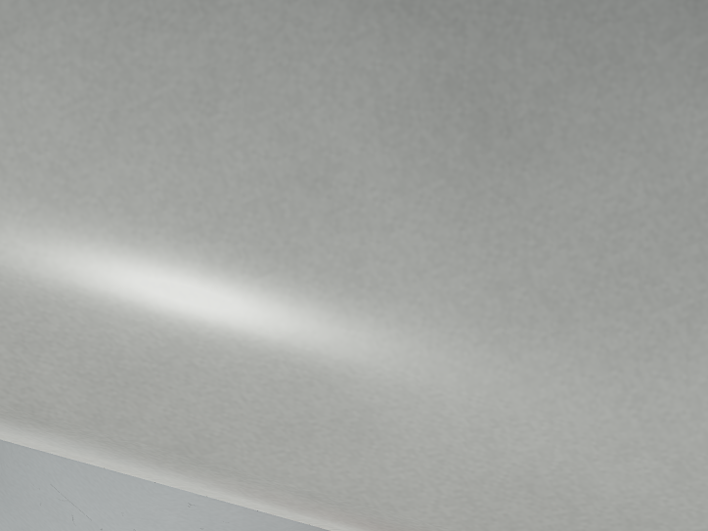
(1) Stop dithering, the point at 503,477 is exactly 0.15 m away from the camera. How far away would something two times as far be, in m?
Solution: 0.3
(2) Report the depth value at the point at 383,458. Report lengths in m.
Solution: 0.151
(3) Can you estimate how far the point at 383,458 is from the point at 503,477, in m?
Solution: 0.009
